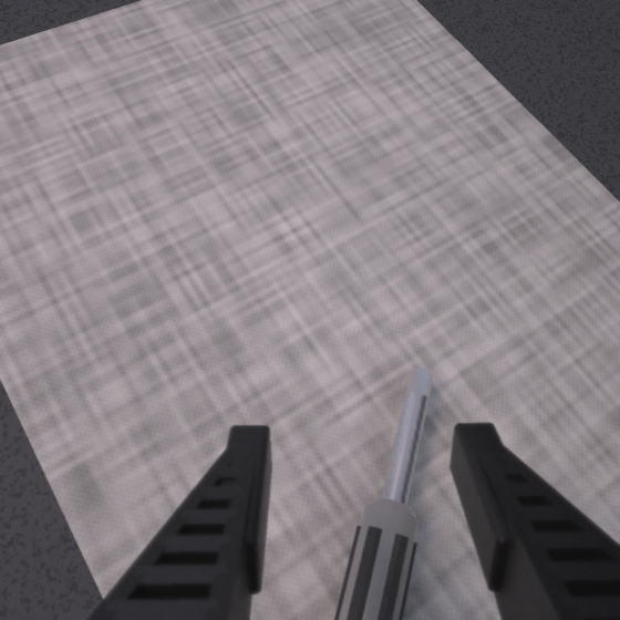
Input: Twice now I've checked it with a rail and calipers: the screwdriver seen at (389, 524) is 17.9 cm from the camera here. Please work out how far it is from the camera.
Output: 17.9 cm
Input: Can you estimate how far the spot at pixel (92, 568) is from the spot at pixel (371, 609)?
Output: 8.8 cm
